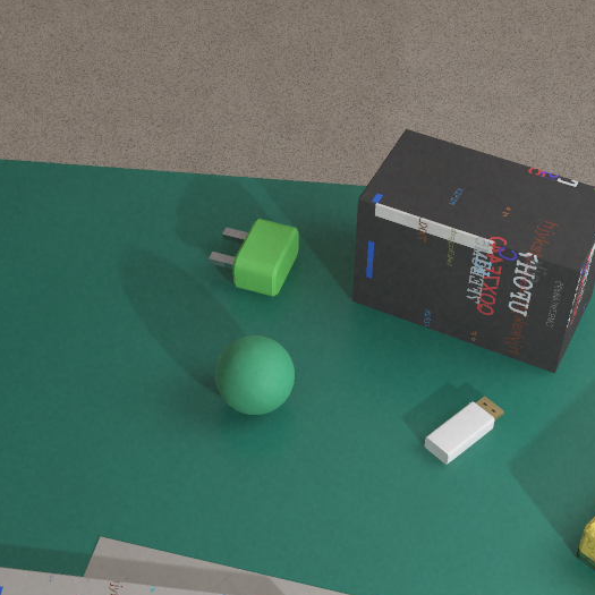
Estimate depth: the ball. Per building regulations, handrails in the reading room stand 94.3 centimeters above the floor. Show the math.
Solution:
True span ≈ 4.1 cm
Opposite edges: (215, 375), (294, 375)
Span in the image = 294 − 215 = 79 px
Focal length ≈ 1250 px
Distance = focal length × true span ÷ span in the image = 1250 × 4.1 ÷ 79 = 64.9 cm
